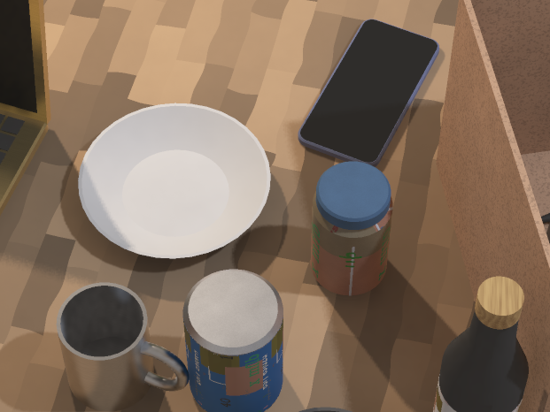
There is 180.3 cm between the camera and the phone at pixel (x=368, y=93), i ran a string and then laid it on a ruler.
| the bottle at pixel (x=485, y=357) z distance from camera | 135.6 cm |
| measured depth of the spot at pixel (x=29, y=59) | 171.1 cm |
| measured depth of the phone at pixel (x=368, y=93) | 180.3 cm |
